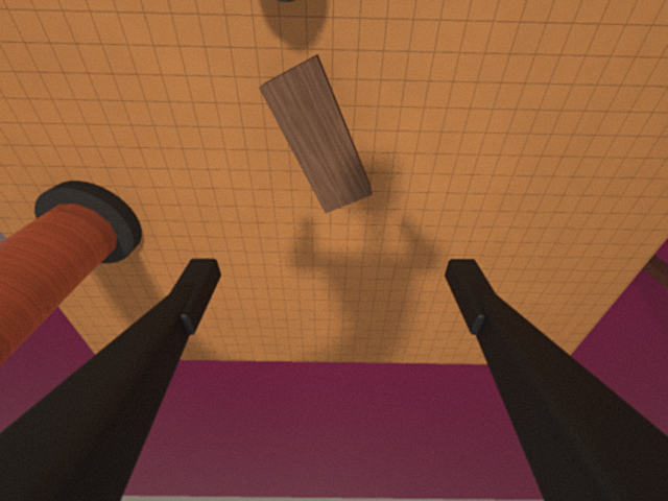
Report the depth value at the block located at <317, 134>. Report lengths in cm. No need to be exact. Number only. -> 24
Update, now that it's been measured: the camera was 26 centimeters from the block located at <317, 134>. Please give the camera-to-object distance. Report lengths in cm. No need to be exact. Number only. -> 26
